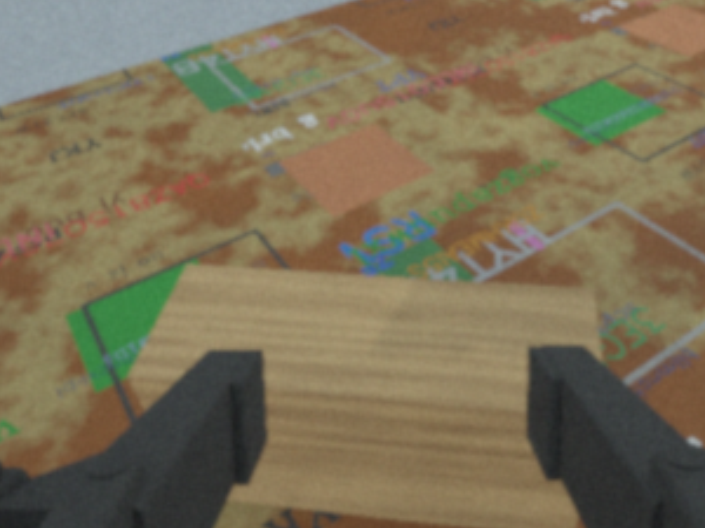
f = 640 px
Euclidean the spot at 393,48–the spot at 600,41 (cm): 15
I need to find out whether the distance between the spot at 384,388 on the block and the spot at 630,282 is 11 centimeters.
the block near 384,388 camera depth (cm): 17
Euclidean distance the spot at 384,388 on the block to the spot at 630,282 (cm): 16.1
